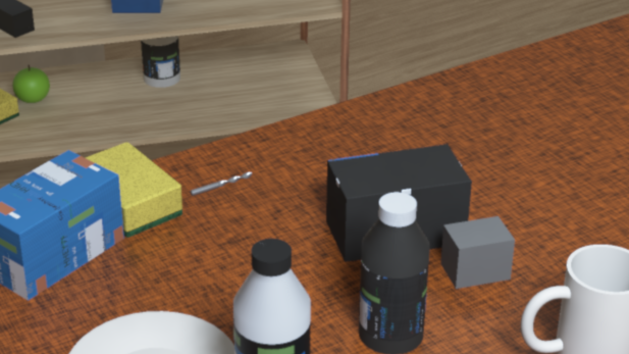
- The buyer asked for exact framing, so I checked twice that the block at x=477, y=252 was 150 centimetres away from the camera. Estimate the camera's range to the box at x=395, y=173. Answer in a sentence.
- The depth is 155 centimetres.
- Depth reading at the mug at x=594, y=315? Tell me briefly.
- 134.3 centimetres.
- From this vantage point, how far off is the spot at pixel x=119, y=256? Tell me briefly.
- 156.2 centimetres.
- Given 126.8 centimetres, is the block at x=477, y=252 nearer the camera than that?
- no
